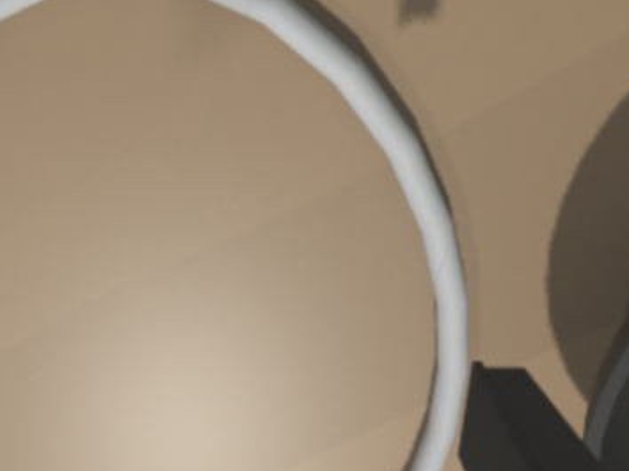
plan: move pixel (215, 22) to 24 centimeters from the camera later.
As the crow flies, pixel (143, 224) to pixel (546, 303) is 8 centimeters.
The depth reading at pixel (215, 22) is 15 centimeters.
